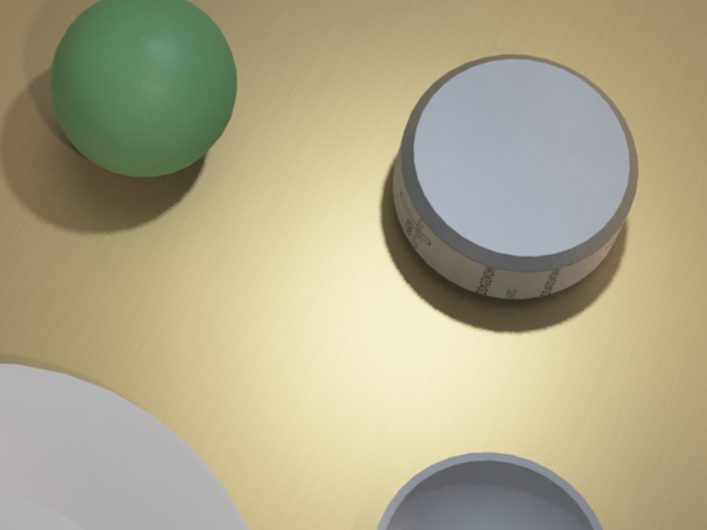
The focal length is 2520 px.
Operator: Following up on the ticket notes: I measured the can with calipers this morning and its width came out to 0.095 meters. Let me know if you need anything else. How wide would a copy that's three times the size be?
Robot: 0.285 meters
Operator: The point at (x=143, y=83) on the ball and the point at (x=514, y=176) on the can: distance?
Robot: 0.154 meters
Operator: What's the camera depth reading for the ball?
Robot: 0.979 meters
